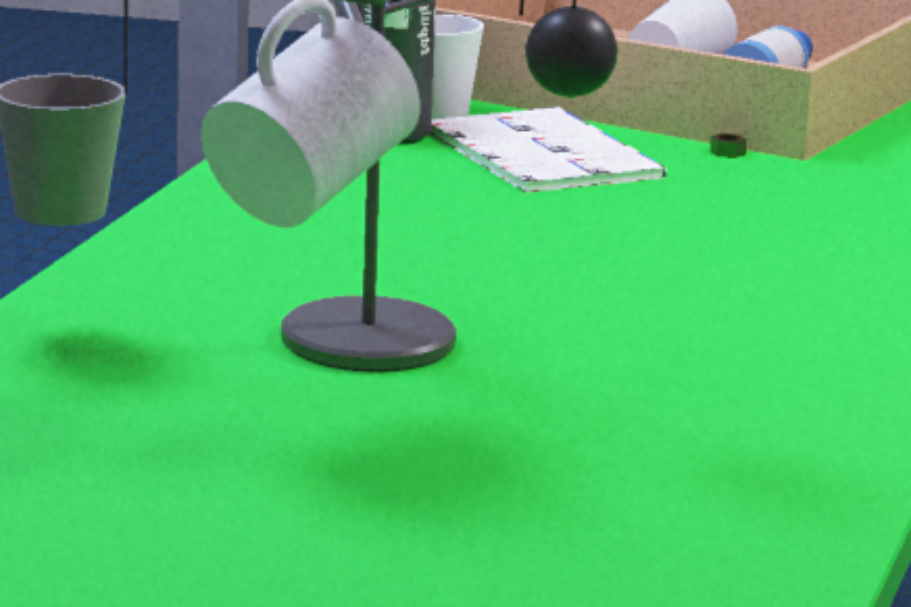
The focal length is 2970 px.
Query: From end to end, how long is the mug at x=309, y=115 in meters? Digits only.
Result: 0.14
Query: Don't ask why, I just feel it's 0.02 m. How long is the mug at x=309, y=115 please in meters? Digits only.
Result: 0.14
